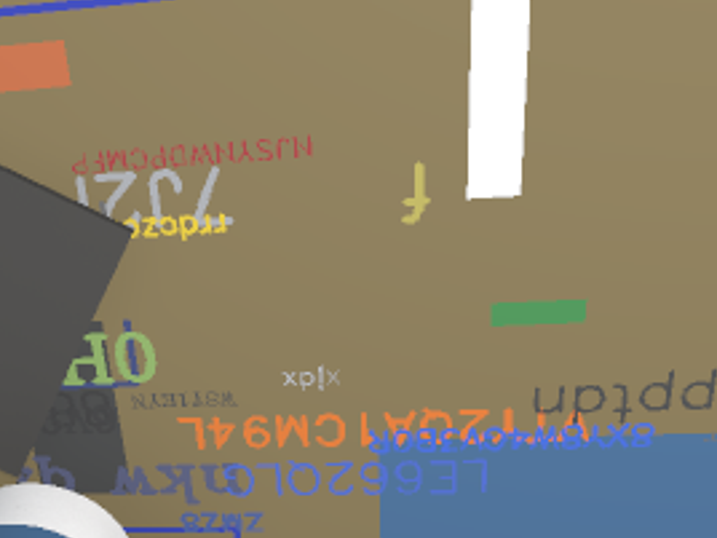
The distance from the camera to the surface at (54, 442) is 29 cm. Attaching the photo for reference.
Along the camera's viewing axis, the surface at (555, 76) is 25 cm out.
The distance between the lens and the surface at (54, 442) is 29 cm.
